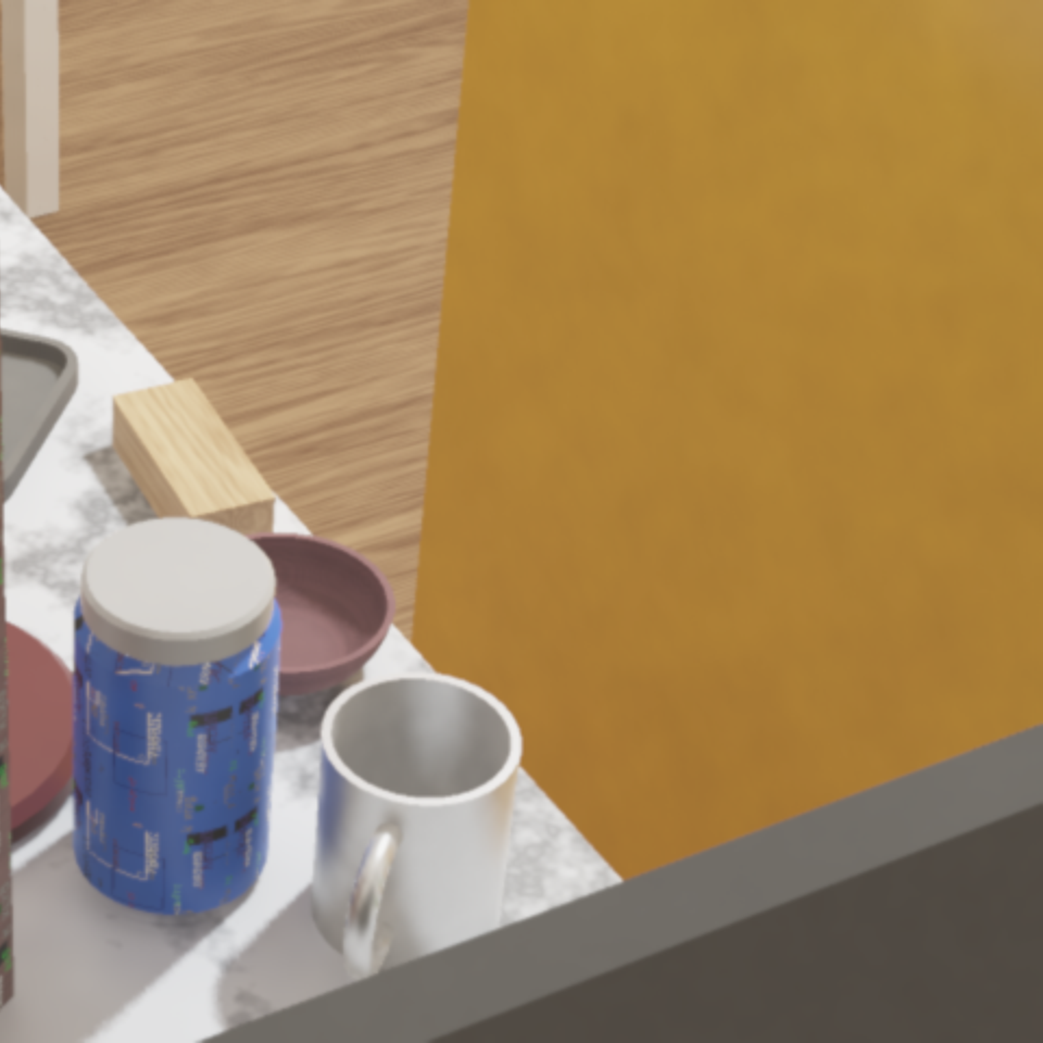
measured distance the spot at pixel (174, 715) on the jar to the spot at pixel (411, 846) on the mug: 0.093 m.
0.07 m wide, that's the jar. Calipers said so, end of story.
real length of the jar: 0.145 m.
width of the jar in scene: 0.07 m.
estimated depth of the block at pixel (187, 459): 1.232 m.
